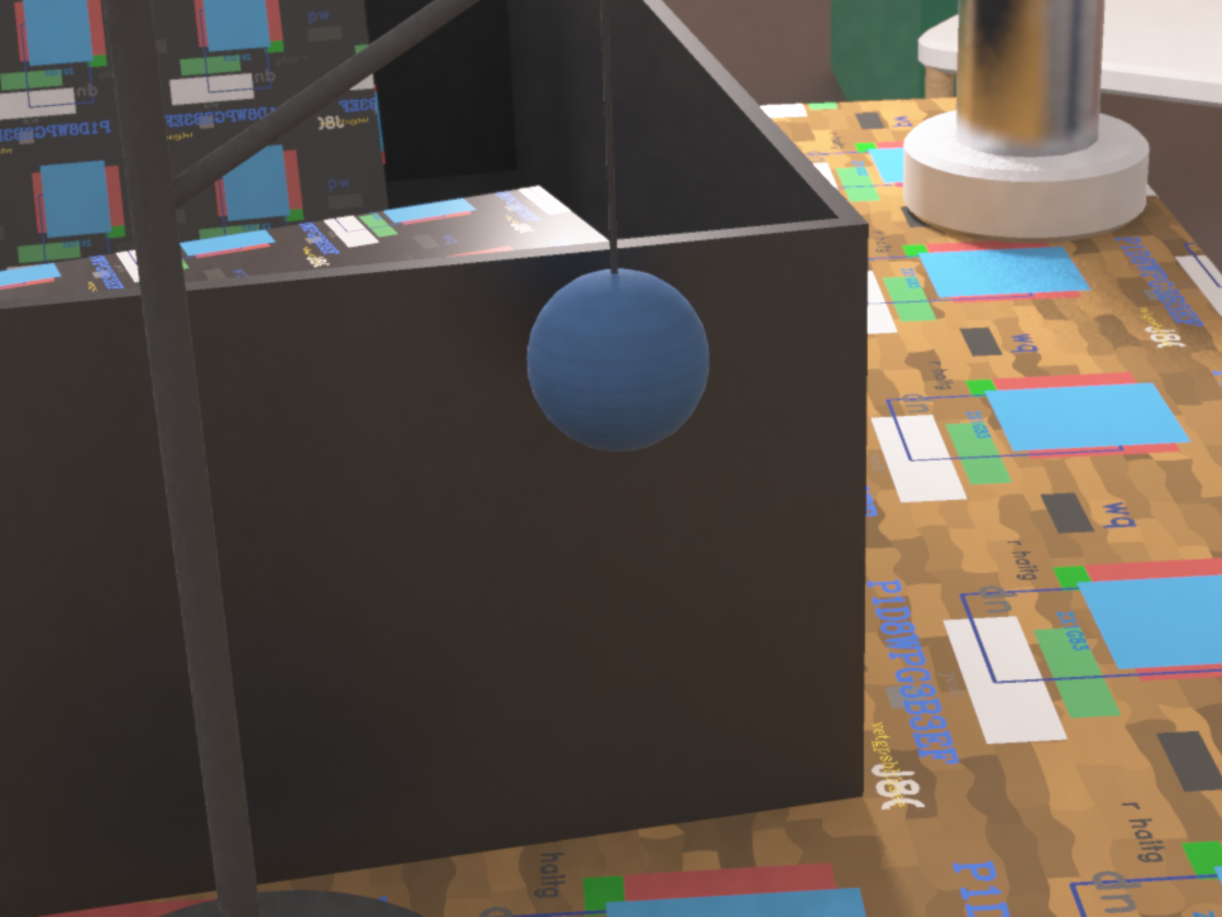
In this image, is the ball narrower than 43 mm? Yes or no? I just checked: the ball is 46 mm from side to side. no
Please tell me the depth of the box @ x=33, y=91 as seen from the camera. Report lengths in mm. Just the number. 1034
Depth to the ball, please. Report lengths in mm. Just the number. 577
